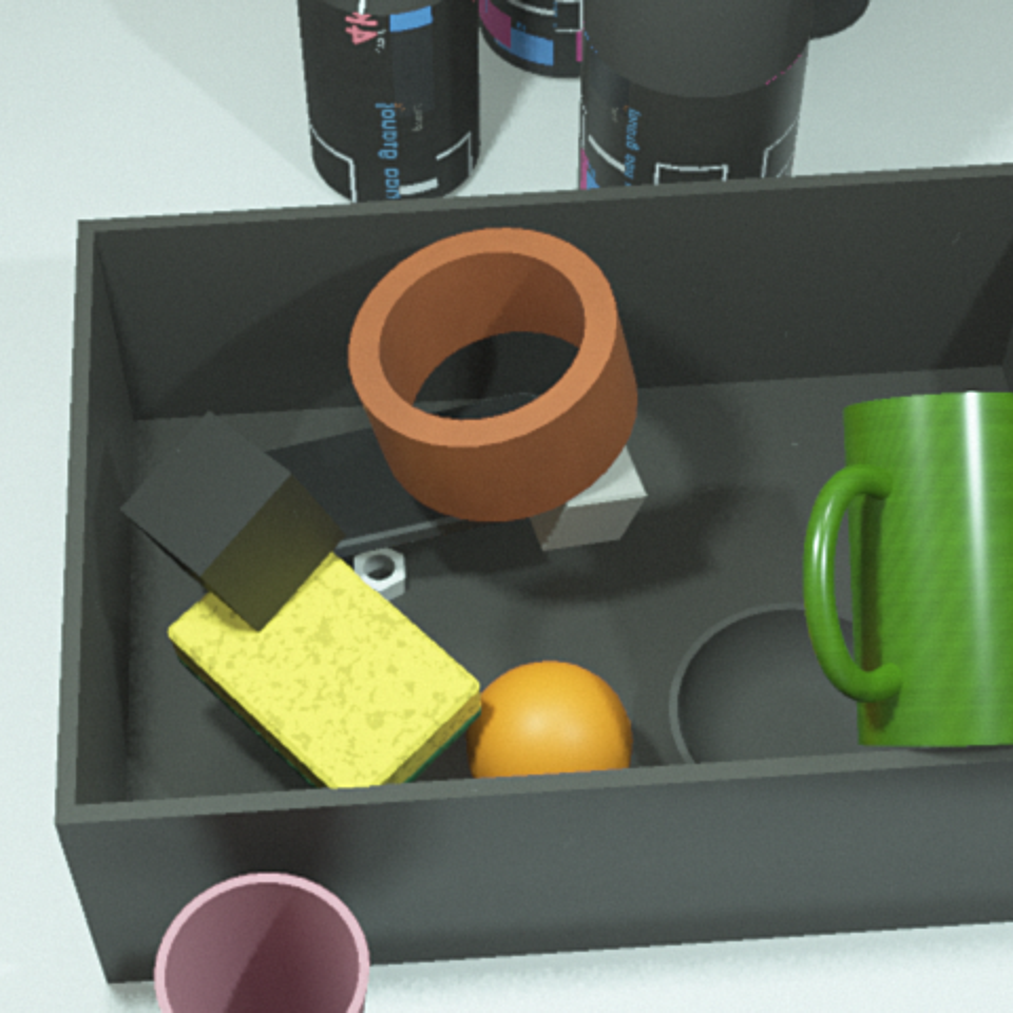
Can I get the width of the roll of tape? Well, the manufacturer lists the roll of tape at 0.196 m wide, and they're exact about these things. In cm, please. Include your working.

Physical size ≈ 19.6 cm (from the question)
There's nothing to calculate: the width is 19.6 cm.
